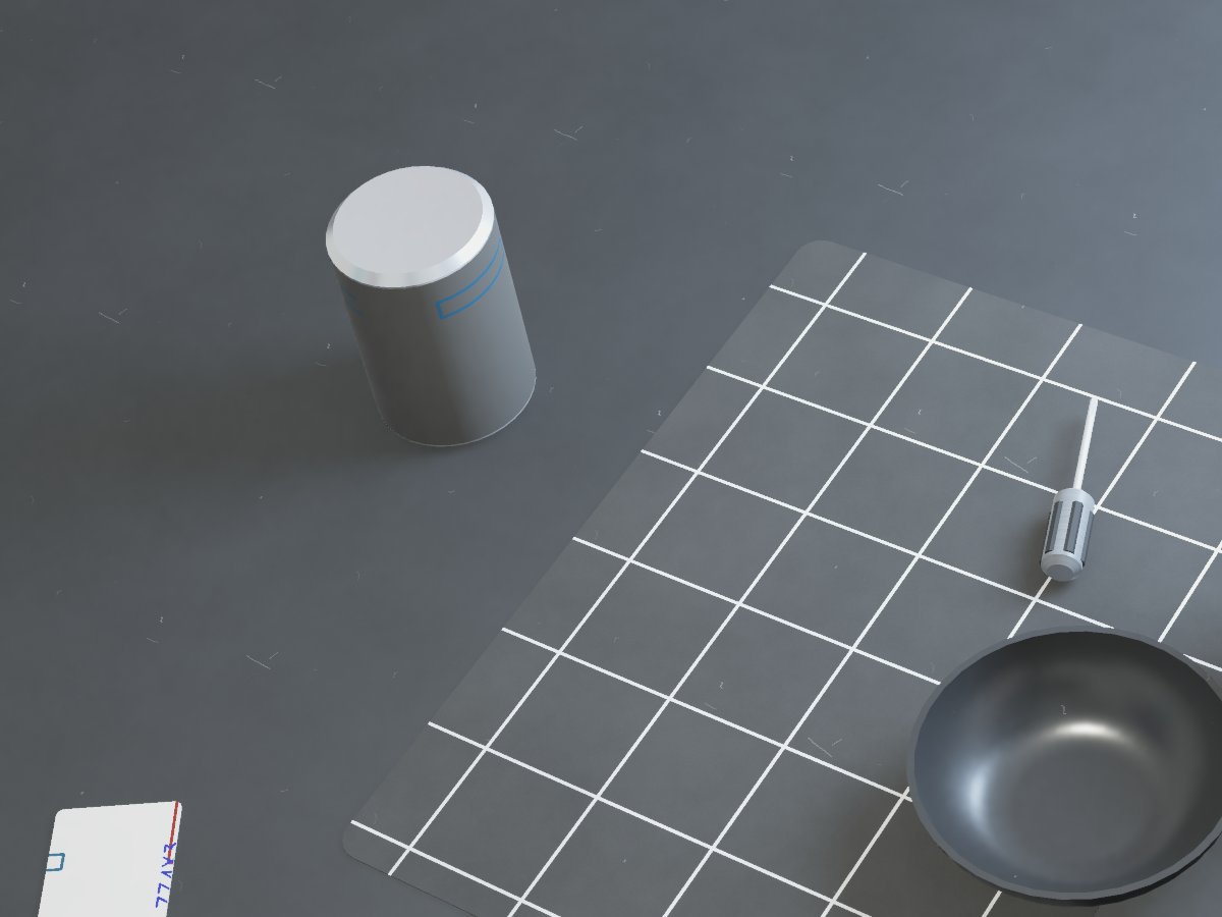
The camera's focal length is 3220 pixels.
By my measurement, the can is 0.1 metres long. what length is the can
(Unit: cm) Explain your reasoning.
Physical size = 10.0 cm (your figure)
No estimate is needed, so the answer is 10.0 cm.
